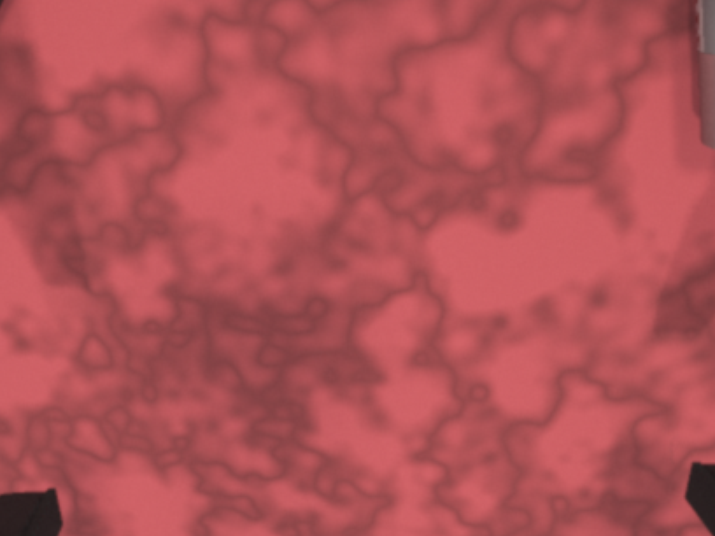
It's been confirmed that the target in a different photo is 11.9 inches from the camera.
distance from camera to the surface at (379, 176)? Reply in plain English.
The distance from the camera to the surface at (379, 176) is 5 inches.
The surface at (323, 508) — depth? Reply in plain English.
The distance from the camera to the surface at (323, 508) is 6.2 inches.
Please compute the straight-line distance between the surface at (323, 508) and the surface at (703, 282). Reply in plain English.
Straight-line distance, the surface at (323, 508) to the surface at (703, 282): 3.4 inches.
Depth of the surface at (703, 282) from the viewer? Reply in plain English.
The camera sees the surface at (703, 282) at a depth of 5.3 inches.
